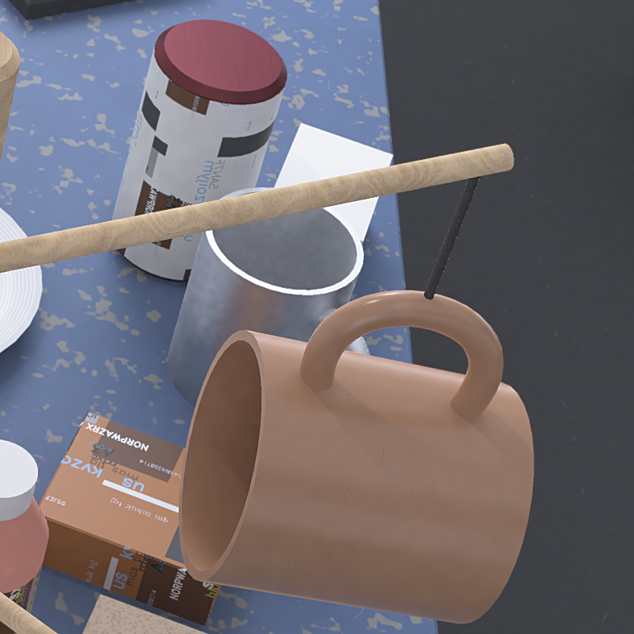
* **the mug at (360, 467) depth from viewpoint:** 57 centimetres.
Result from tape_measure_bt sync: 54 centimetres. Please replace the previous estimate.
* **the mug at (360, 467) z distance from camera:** 54 centimetres.
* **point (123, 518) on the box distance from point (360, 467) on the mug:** 31 centimetres.
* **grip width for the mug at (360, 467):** 10 centimetres.
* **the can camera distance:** 93 centimetres.
